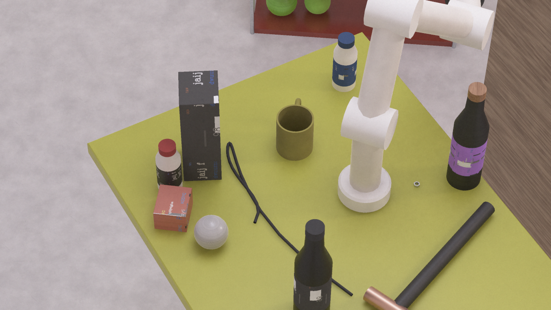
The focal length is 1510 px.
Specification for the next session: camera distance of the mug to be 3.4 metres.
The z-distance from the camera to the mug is 2.61 metres.
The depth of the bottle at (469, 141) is 2.52 metres.
